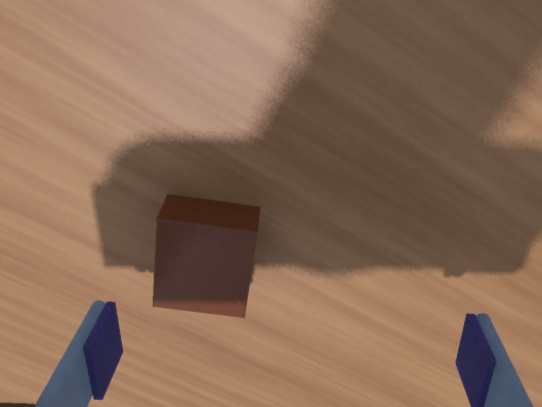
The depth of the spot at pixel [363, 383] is 19.1cm.
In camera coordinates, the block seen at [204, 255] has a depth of 14.7cm.
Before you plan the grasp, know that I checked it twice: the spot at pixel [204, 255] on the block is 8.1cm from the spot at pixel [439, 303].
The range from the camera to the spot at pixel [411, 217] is 15.6cm.
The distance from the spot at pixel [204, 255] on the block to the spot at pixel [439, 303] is 8.1cm.
